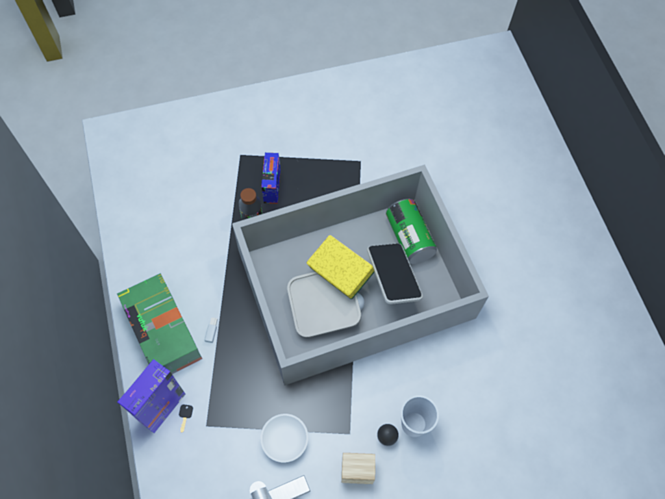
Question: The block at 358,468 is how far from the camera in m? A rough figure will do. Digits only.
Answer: 1.24

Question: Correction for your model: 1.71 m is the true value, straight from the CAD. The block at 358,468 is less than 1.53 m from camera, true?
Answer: No

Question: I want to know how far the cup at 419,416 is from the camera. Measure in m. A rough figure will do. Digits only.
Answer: 1.84

